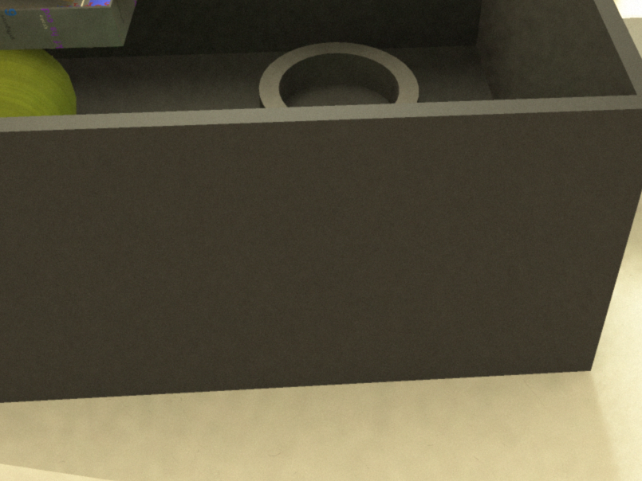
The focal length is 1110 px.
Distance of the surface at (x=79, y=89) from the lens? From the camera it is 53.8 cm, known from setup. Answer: 53.8 cm
